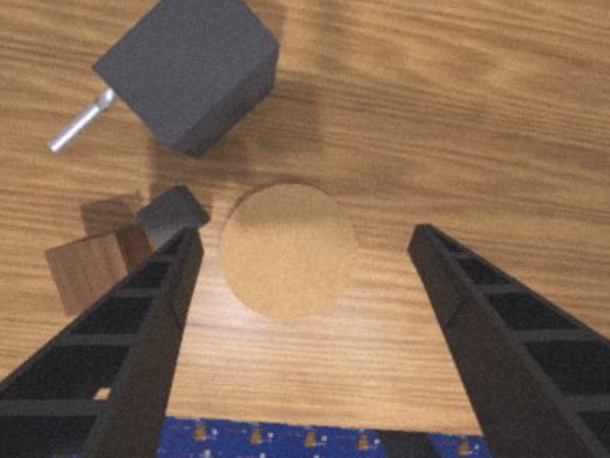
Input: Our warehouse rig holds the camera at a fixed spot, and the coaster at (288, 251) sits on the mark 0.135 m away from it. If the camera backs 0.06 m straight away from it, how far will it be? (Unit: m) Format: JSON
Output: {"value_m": 0.195}
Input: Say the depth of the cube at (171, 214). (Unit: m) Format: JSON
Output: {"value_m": 0.107}
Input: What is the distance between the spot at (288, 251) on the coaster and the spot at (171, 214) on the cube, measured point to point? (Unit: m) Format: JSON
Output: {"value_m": 0.055}
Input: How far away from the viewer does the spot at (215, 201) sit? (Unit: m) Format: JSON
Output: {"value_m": 0.128}
